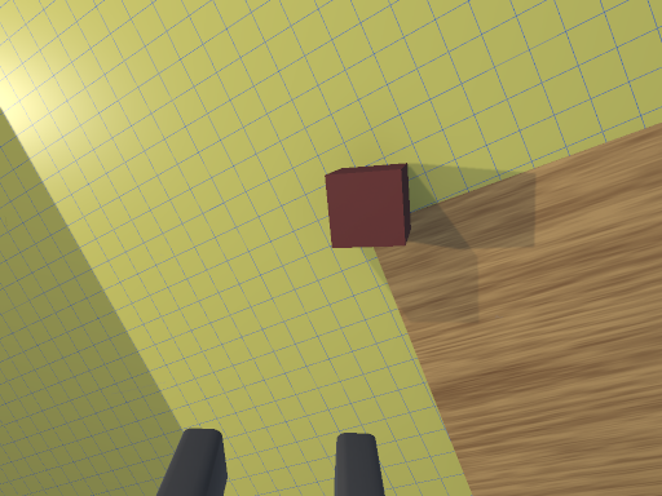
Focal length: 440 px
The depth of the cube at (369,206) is 19 cm.
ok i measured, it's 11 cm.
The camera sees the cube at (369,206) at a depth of 11 cm.
